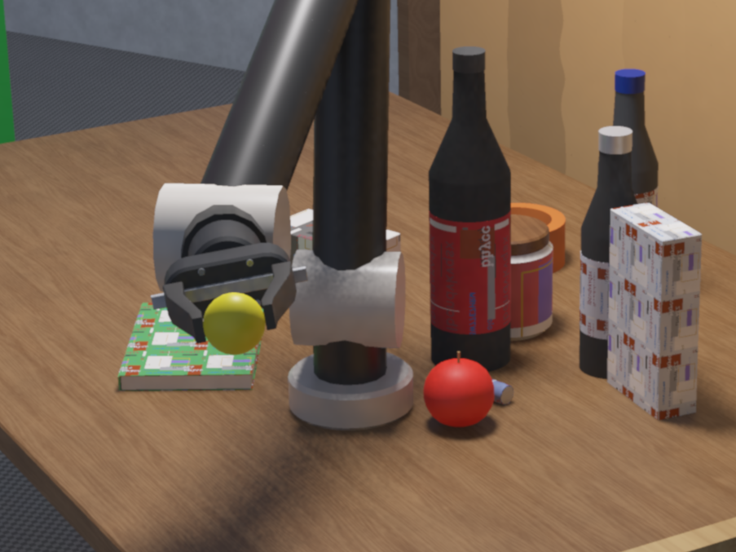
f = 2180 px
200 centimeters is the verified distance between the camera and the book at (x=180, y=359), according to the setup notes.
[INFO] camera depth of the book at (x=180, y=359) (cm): 200
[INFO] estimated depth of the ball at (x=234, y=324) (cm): 135
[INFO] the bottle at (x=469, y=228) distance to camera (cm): 194
